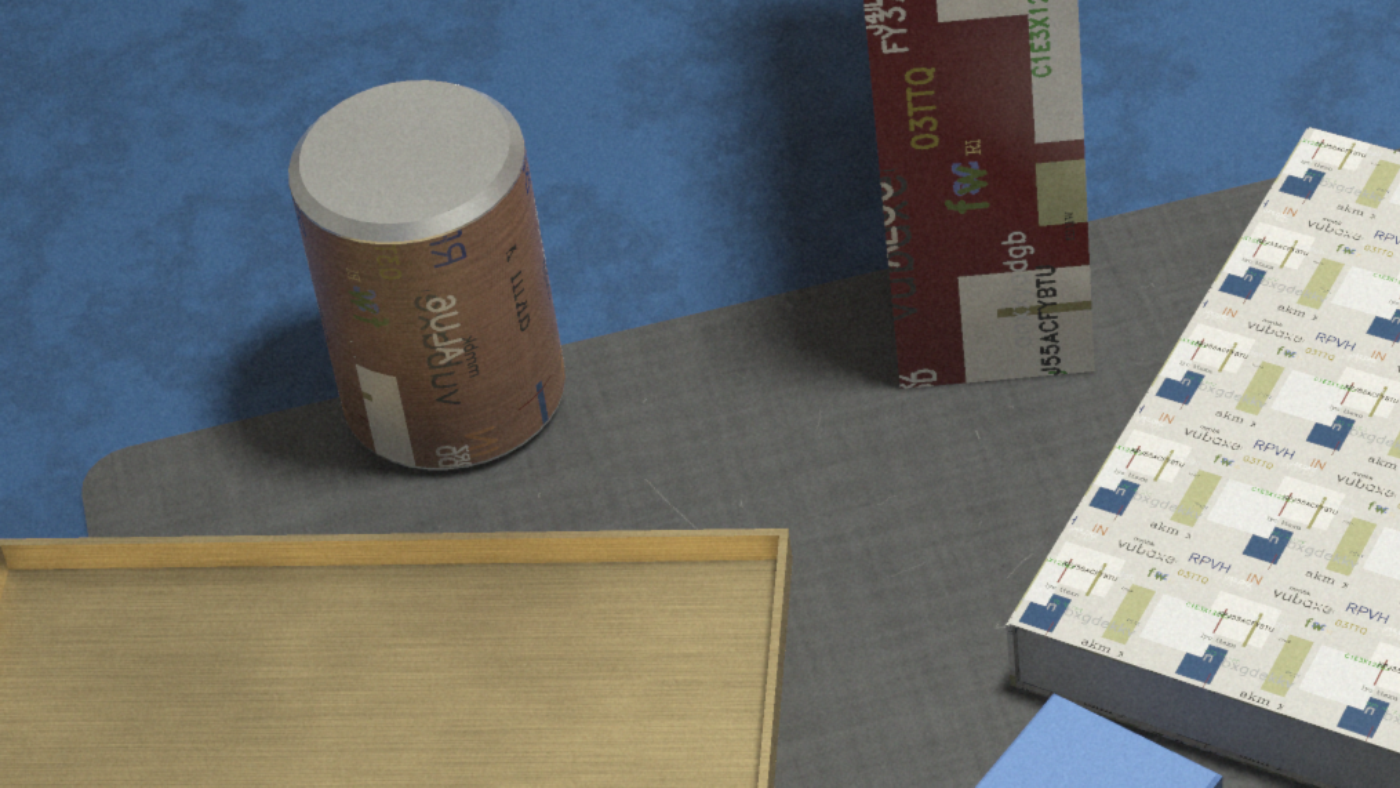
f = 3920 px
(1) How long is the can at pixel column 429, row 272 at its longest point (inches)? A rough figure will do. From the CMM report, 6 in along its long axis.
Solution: 6
